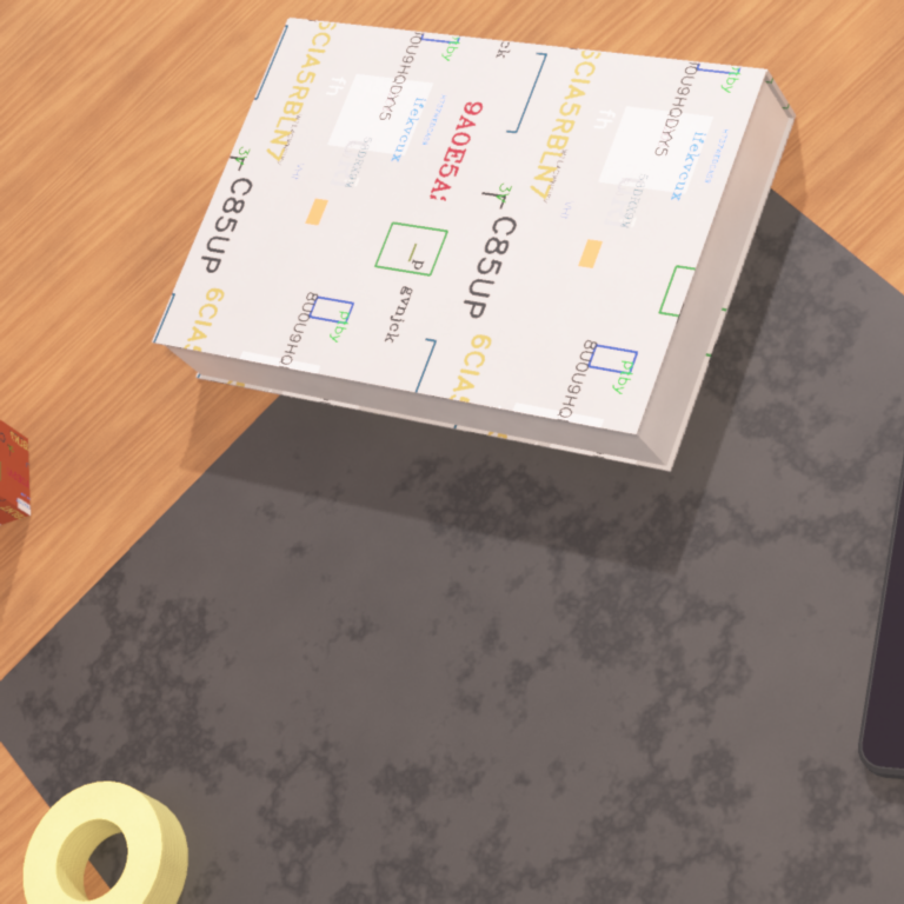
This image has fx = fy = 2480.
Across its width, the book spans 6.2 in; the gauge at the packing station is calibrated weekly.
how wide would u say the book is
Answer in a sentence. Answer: You said it's 6.2 in.
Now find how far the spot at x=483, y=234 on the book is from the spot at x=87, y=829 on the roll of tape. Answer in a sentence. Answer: It comes to 10.8 in.
